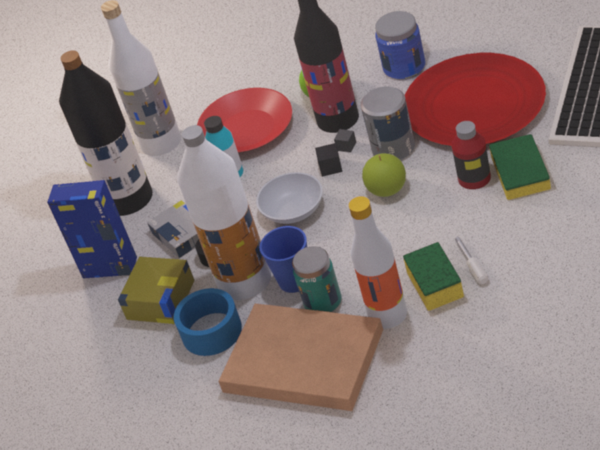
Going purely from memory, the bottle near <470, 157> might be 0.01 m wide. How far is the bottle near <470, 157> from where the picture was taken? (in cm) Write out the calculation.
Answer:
Physical size ≈ 5.3 cm
Endpoints: (453, 158), (486, 152)
Size in pixels = √((486 − 453)² + (158 − 152)²) = 34 px
Focal length ≈ 1400 px
Depth = focal length × physical size / size in pixels = 1400 × 5.3 / 34 = 218.2 cm
